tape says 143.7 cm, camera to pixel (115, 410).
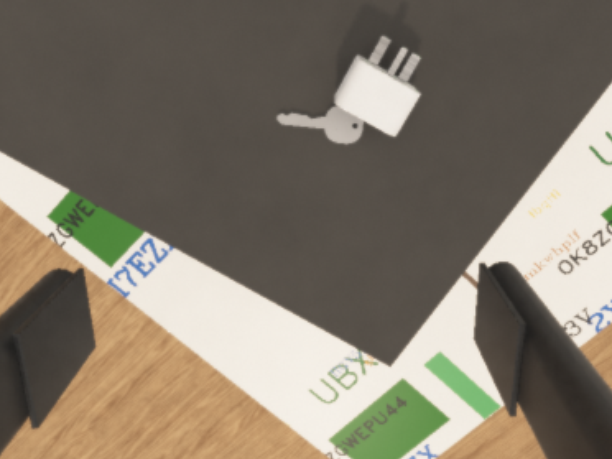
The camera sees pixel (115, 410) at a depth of 143.7 cm.
